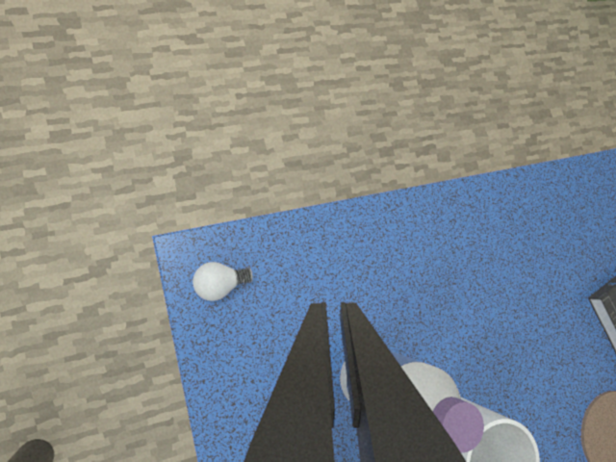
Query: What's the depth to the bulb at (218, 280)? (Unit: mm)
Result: roughly 336 mm
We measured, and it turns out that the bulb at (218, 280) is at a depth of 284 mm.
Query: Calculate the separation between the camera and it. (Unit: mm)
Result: 284 mm
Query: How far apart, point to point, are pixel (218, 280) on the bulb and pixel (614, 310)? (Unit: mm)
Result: roughly 363 mm
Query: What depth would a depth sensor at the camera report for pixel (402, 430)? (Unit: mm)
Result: roughly 71 mm
